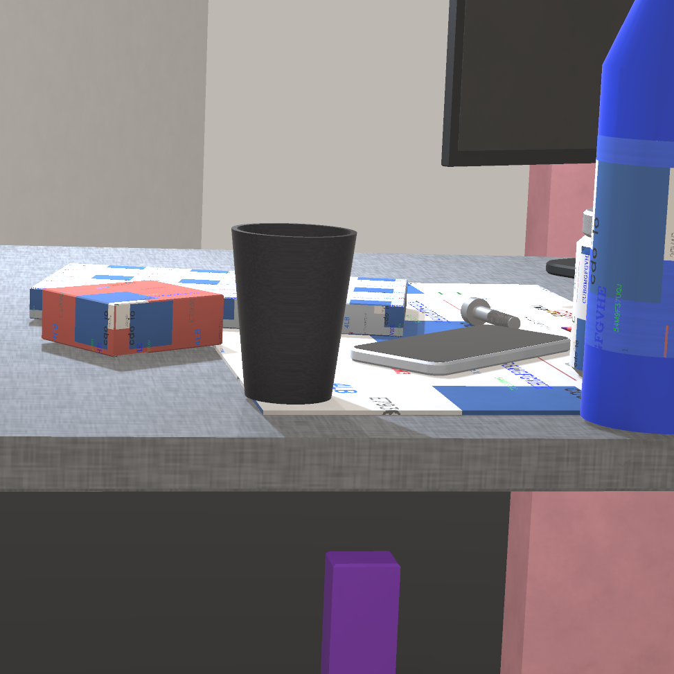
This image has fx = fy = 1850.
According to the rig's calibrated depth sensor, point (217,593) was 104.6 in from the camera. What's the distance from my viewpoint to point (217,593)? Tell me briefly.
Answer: I'll go with the given 104.6 in.
